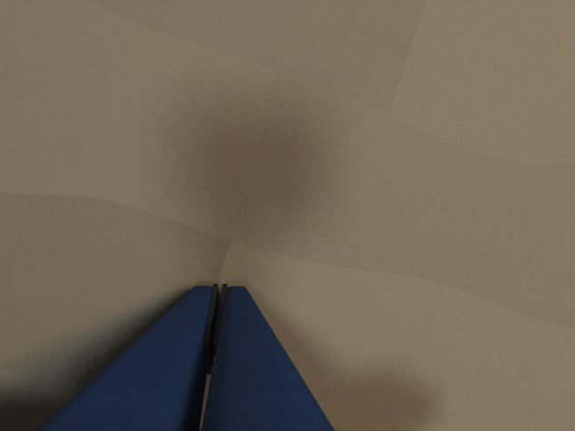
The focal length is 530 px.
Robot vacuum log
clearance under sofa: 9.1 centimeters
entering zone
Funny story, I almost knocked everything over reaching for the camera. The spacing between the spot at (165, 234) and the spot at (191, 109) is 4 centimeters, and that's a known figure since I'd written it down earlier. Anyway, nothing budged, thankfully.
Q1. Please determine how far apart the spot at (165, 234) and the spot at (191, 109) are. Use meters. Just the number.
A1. 0.04

